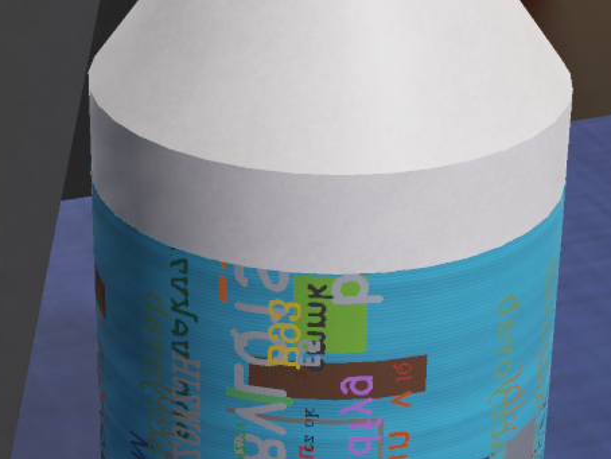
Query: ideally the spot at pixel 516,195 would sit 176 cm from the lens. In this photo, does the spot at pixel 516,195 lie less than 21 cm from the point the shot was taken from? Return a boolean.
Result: false
